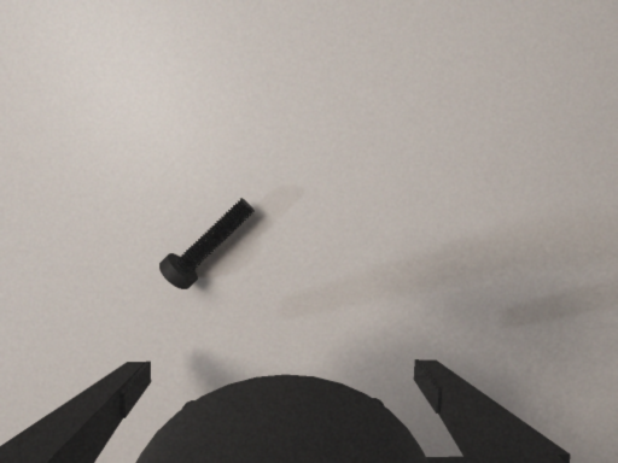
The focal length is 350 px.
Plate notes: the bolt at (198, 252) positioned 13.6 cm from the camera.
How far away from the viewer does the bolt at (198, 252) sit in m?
0.136
